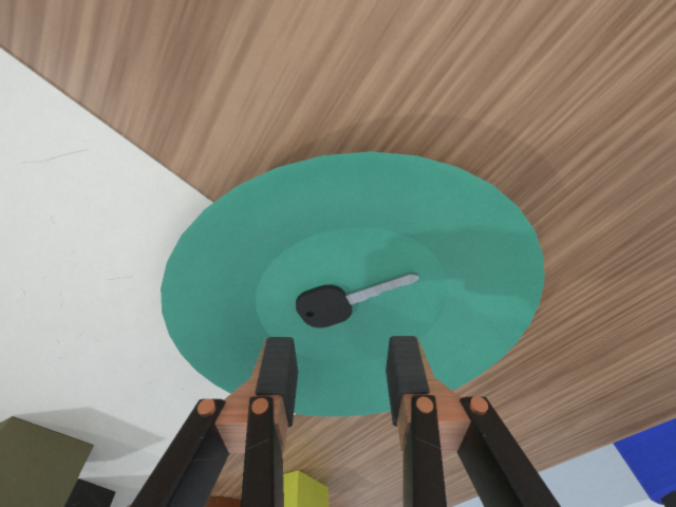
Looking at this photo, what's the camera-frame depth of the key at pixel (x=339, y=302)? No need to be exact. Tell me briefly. Depth: 15 centimetres.
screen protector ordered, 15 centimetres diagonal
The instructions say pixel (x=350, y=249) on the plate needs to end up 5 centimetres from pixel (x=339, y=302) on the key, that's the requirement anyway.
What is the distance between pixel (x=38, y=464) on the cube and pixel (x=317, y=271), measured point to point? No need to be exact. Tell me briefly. Looks like 23 centimetres.
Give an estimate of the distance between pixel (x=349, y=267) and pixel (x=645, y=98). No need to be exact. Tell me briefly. 12 centimetres
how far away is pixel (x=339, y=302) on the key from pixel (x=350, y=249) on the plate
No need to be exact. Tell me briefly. I'd say 3 centimetres.
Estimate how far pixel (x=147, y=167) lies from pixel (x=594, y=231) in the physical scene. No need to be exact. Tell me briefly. 18 centimetres
